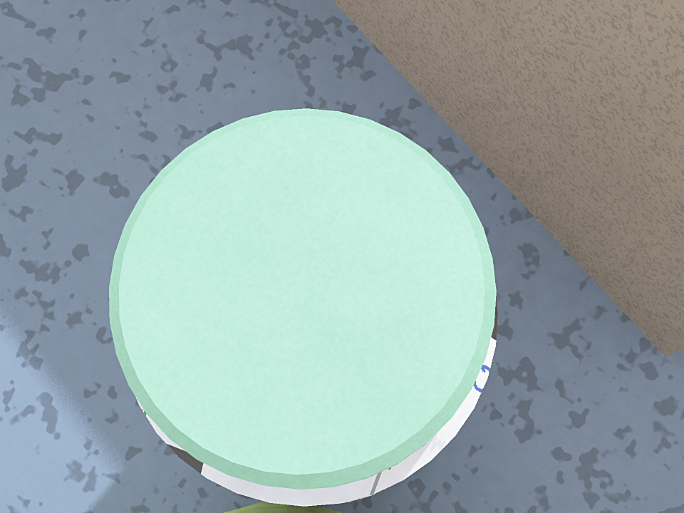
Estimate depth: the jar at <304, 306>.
about 0.153 metres
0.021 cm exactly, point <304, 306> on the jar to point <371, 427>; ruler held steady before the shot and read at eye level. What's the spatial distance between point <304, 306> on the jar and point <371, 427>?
Roughly 0.021 metres. The 0.021 cm figure must have the wrong number or unit.
